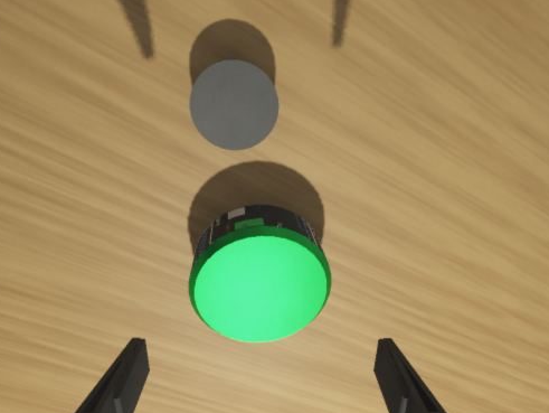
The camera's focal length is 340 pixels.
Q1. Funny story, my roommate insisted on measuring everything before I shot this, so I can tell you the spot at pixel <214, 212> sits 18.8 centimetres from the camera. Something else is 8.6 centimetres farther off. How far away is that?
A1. 27.4 centimetres

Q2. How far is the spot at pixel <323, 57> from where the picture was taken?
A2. 15.8 centimetres

